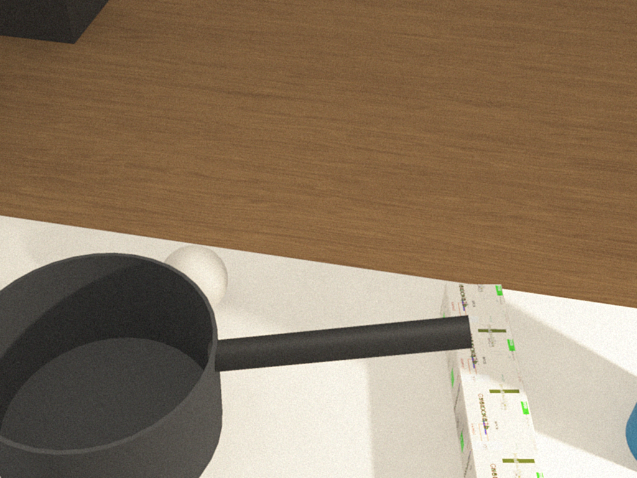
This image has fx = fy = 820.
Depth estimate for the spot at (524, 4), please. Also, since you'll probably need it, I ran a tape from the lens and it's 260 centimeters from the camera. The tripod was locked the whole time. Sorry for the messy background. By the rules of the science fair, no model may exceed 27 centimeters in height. 260 centimeters
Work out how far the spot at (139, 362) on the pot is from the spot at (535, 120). 170.7 centimeters
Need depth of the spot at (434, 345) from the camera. 51.8 centimeters
